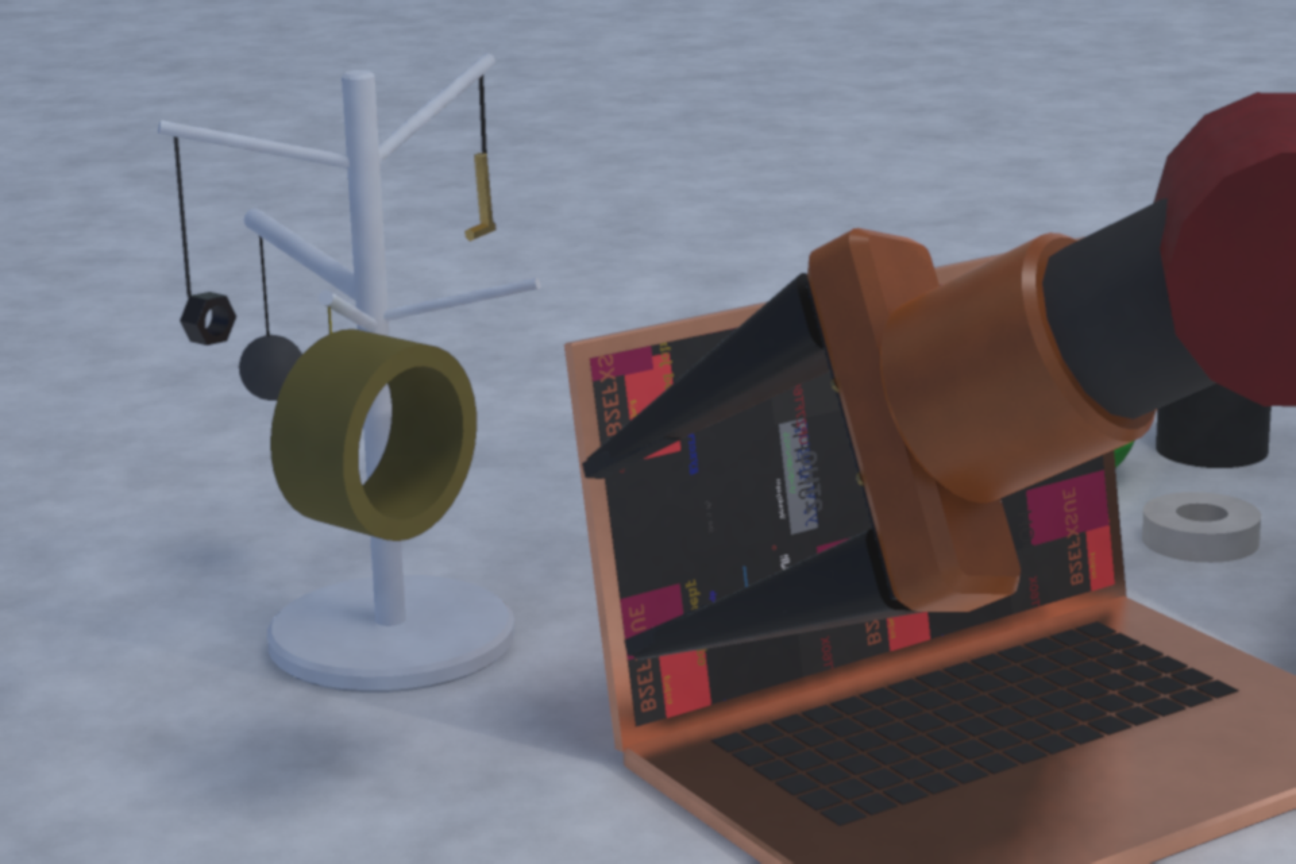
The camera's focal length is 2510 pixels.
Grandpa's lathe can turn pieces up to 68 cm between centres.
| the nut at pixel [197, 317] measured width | 2.9 cm |
